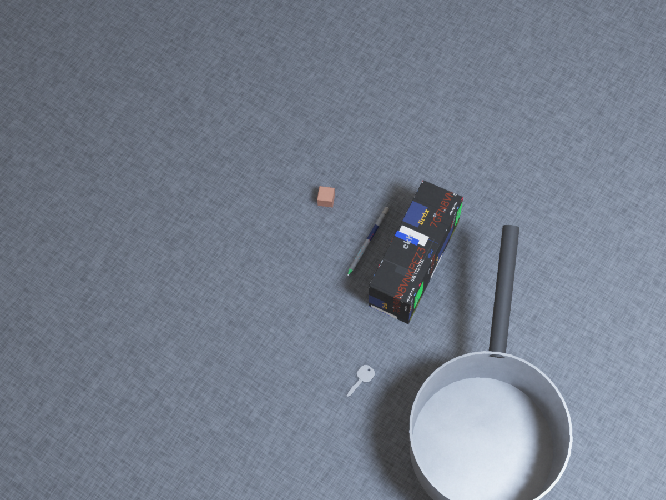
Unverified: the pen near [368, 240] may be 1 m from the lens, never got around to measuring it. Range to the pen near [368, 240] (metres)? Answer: The distance from the camera to the pen near [368, 240] is 1.44 m.
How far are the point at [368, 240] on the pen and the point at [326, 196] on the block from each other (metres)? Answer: From the point at [368, 240] on the pen to the point at [326, 196] on the block it is 0.09 m.
